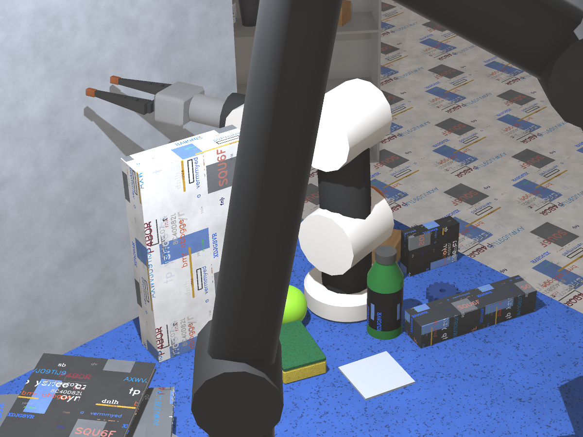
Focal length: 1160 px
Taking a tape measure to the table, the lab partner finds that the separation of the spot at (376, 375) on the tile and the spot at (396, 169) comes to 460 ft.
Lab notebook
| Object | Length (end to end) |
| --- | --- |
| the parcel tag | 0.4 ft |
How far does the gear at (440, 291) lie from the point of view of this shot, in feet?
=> 5.7 ft
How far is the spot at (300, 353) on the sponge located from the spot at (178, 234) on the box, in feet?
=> 0.8 ft
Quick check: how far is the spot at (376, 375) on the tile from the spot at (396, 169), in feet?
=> That 460 ft doesn't fit this picture. I'd estimate 6.9 ft.
